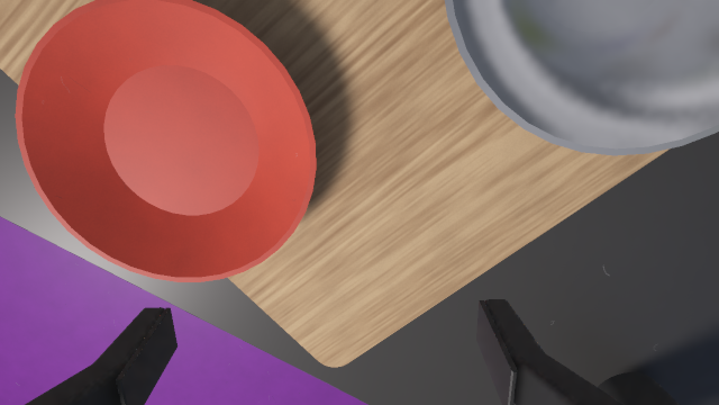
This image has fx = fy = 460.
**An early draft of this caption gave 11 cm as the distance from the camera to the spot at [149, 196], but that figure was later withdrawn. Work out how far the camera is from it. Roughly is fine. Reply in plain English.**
The depth at the spot at [149, 196] is 25 cm.

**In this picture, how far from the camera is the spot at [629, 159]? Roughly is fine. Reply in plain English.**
The z-distance from the camera to the spot at [629, 159] is 25 cm.

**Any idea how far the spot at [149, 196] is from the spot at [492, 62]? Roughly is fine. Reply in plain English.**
The segment joining the spot at [149, 196] and the spot at [492, 62] has a length of 19 cm.

